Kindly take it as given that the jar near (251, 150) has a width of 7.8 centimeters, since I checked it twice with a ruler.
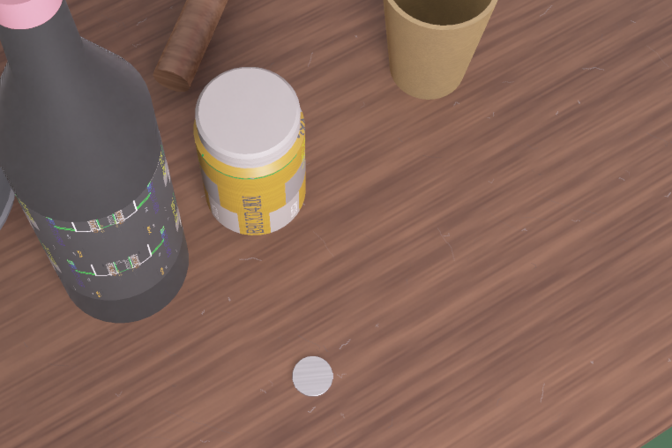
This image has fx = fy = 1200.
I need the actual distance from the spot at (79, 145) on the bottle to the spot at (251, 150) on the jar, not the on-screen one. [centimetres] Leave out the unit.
17.4
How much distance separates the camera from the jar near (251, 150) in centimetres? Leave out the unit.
84.3
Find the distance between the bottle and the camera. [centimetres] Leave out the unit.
69.4
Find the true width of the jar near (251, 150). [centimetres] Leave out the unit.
7.8
